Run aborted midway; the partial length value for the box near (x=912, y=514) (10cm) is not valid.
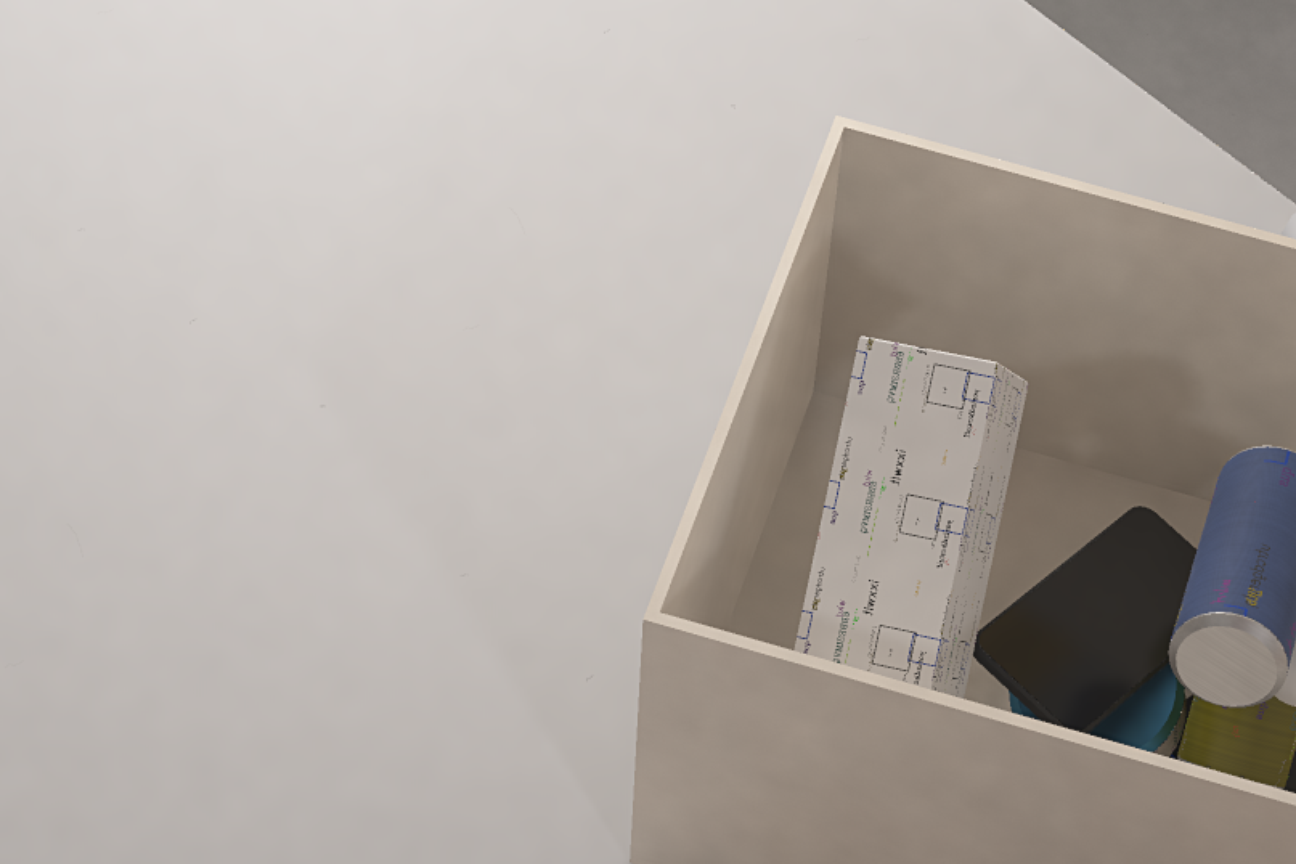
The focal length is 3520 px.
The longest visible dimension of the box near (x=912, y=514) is 15cm.
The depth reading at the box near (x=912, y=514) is 157cm.
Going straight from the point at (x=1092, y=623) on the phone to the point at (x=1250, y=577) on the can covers 15cm.
